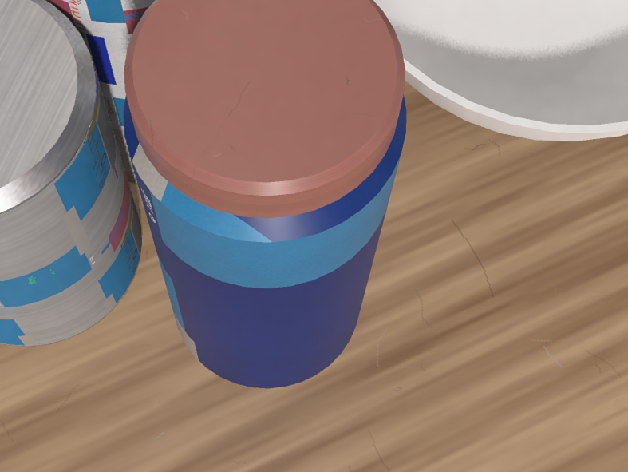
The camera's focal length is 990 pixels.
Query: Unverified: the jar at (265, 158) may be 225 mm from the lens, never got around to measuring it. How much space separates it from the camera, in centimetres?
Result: 19.9
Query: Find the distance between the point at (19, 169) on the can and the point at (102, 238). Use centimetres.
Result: 5.7
